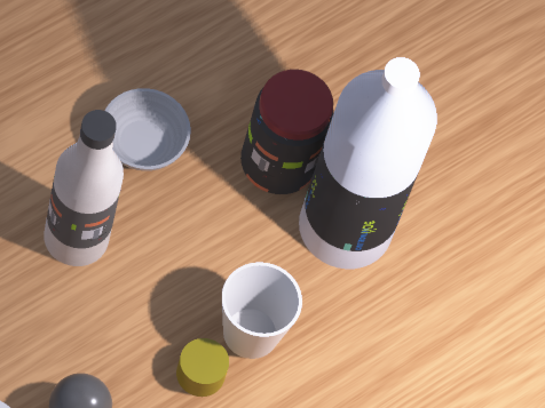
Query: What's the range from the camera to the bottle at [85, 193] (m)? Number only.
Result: 3.03
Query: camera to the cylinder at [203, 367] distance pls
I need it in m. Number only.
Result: 3.1
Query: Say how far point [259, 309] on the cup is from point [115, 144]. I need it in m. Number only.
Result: 0.21
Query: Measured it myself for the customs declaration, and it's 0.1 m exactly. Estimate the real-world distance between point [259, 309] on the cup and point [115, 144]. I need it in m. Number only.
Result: 0.1
